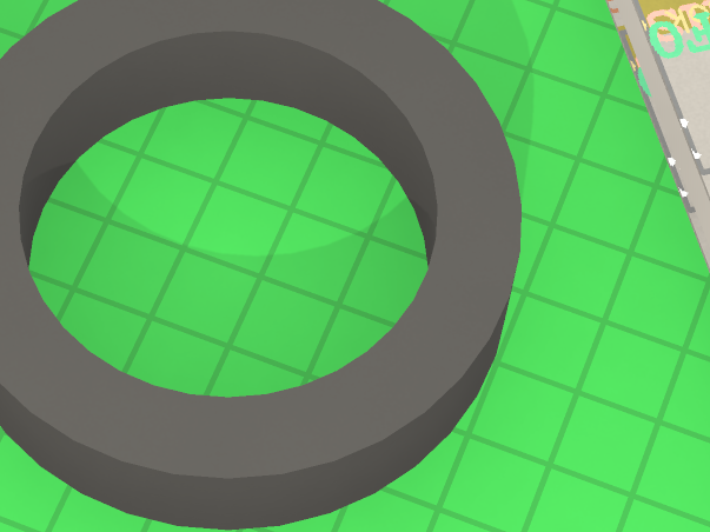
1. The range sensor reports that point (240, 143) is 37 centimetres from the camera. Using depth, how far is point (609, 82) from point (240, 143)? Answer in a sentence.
The segment joining point (609, 82) and point (240, 143) has a length of 5.8 centimetres.
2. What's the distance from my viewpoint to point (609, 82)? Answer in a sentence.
The camera is separated from point (609, 82) by 37.8 centimetres.
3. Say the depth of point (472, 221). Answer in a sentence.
The depth at point (472, 221) is 34.4 centimetres.
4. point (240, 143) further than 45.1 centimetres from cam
no
